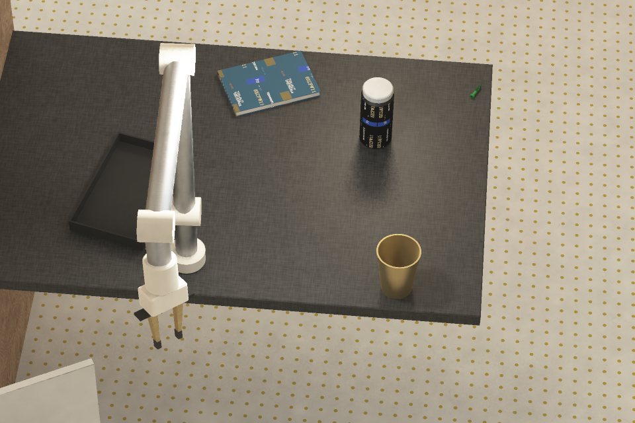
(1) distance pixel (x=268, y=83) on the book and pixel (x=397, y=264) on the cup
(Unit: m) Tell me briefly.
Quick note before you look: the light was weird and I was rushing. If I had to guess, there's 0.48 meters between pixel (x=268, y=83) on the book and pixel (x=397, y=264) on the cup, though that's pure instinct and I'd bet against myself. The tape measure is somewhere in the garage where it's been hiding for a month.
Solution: Roughly 0.56 meters.
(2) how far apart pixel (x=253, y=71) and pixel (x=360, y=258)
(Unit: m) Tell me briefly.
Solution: roughly 0.54 meters
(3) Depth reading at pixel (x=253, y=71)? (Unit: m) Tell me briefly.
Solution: 4.58 meters, roughly.
